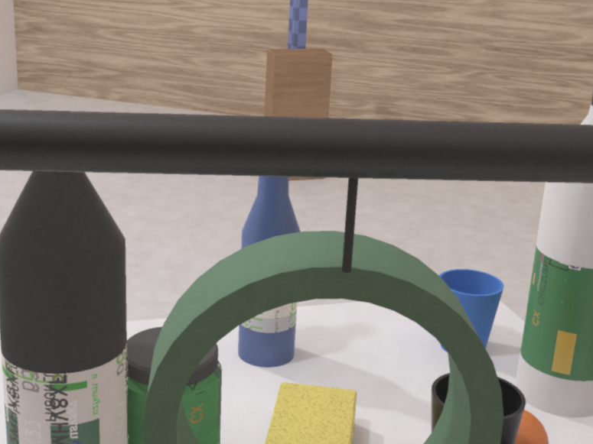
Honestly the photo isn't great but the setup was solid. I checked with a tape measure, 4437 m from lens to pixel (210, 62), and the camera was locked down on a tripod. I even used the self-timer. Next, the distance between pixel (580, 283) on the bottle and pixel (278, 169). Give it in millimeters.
691 mm
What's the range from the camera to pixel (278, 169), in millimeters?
204 mm
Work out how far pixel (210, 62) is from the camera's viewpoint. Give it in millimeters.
That 4437 m doesn't fit this picture. I'd estimate 4437 mm.
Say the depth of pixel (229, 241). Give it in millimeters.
2932 mm
